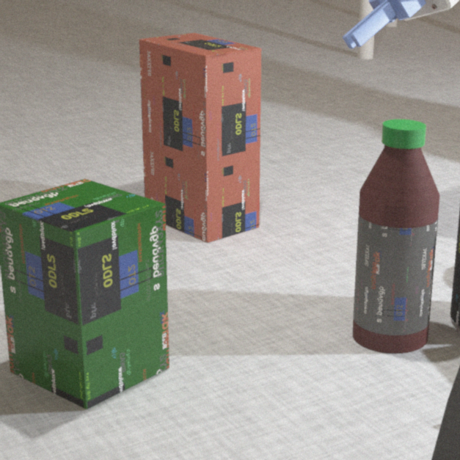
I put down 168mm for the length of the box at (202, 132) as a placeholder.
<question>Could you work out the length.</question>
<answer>approx. 189mm</answer>
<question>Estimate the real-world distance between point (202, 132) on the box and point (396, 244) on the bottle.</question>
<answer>approx. 264mm</answer>
